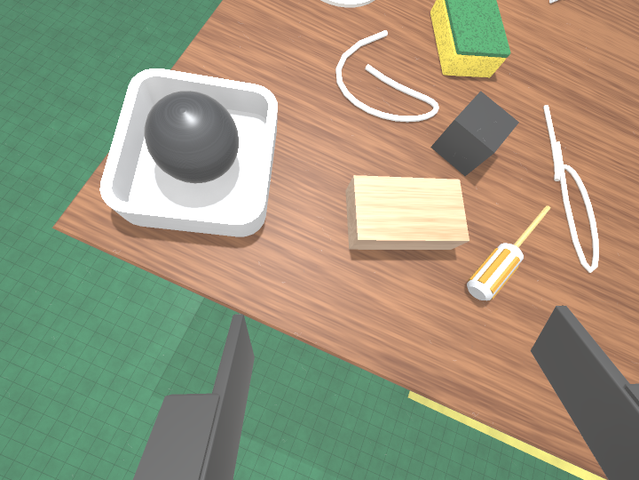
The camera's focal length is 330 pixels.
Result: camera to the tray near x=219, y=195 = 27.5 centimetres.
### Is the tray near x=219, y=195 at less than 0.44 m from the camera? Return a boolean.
true

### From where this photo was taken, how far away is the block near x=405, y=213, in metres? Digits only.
0.265

